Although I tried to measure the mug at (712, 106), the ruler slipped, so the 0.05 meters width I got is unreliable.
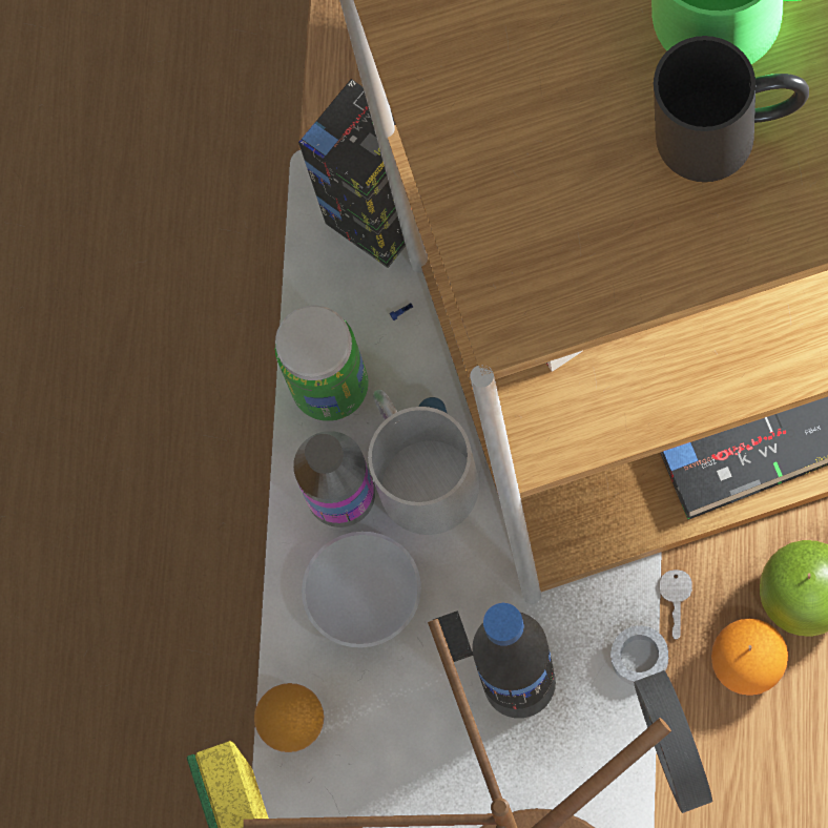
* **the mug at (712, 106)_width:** 0.09 meters
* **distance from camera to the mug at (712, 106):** 2.22 meters
